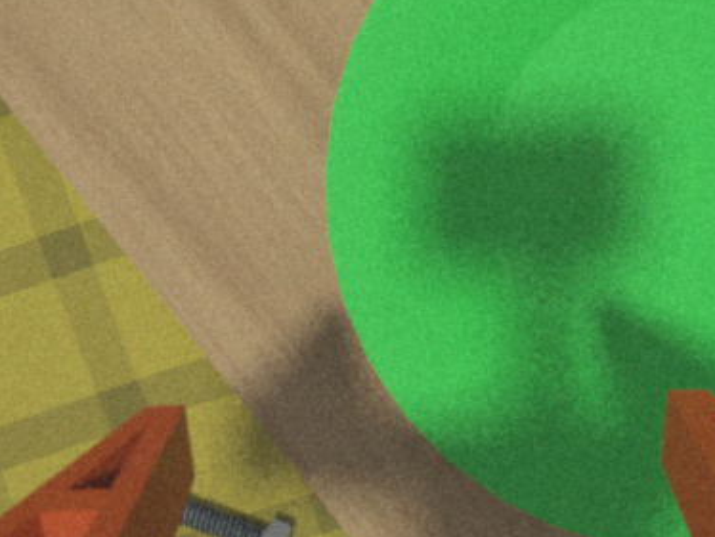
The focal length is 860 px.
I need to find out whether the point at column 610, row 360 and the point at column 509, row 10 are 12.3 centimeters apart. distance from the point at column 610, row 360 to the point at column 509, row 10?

Estimated: 9.4 centimeters.

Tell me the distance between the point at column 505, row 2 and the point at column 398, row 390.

They're about 10 centimeters apart.

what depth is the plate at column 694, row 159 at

Depth: 21.3 centimeters.

